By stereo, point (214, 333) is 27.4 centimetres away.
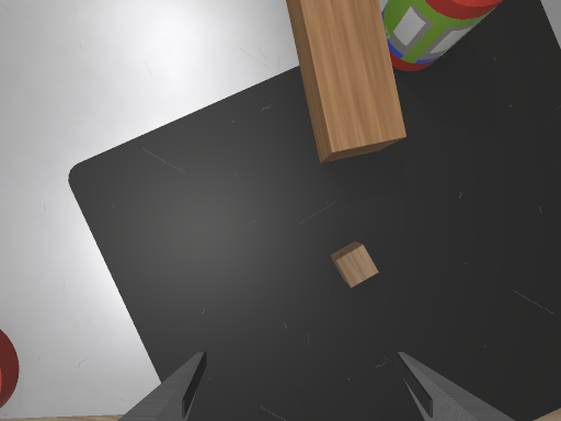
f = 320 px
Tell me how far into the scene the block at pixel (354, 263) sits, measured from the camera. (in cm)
Roughly 25 centimetres.
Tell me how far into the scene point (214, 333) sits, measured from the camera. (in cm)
27.4 centimetres.
